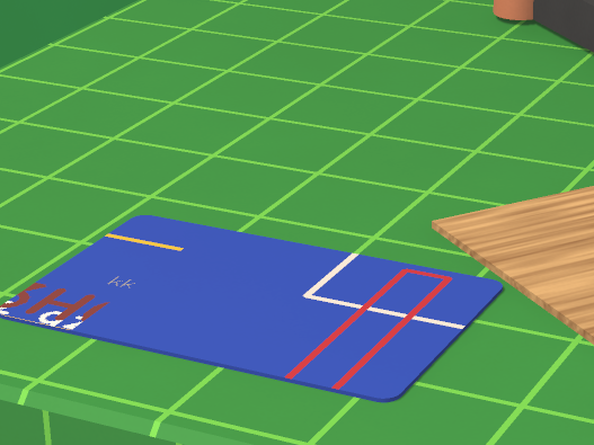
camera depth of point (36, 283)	38 cm.
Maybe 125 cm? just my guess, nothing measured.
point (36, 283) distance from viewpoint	38 cm.
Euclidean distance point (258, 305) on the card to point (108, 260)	4 cm.
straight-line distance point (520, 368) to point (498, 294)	3 cm.
